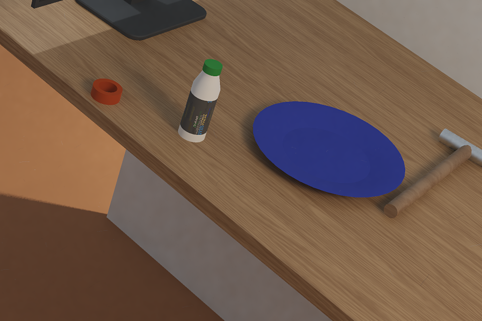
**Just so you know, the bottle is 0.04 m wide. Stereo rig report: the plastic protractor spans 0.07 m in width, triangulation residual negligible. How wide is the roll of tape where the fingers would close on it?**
0.04 m

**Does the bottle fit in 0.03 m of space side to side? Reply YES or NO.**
NO

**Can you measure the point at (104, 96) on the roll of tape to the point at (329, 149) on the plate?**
0.35 m

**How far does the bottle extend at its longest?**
0.13 m

